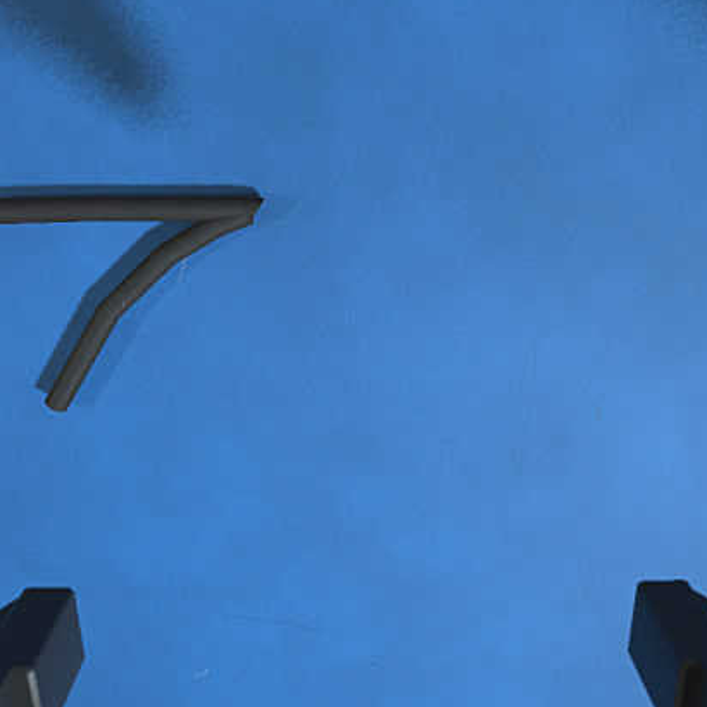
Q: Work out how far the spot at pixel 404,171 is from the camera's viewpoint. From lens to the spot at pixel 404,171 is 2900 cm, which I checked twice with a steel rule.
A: That 2900 cm doesn't fit this picture. I'd estimate 17.9 cm.
